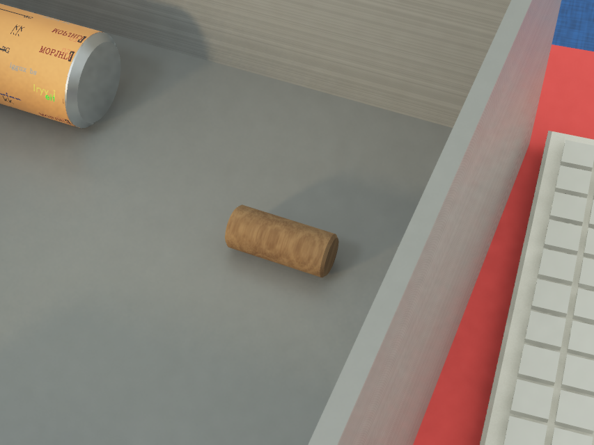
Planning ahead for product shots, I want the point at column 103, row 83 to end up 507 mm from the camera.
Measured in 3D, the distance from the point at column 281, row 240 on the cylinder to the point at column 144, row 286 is 71 mm.
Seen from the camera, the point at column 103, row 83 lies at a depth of 571 mm.
